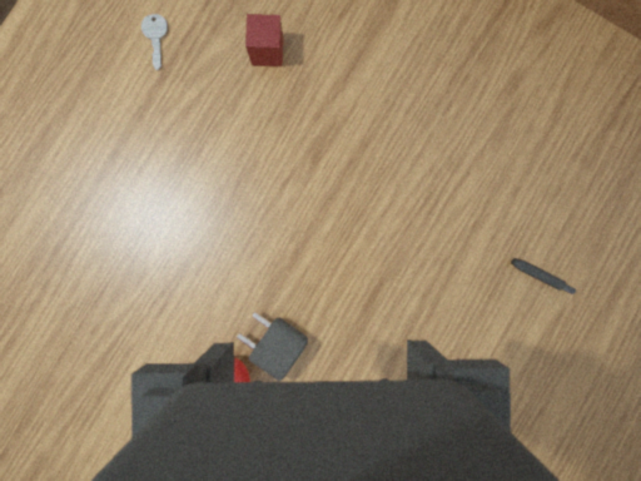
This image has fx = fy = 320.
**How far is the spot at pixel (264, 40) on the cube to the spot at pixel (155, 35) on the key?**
approx. 92 millimeters

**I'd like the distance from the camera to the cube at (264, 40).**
approx. 232 millimeters

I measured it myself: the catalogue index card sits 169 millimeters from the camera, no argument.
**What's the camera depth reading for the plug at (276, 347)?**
approx. 228 millimeters

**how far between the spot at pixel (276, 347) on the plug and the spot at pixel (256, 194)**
approx. 115 millimeters

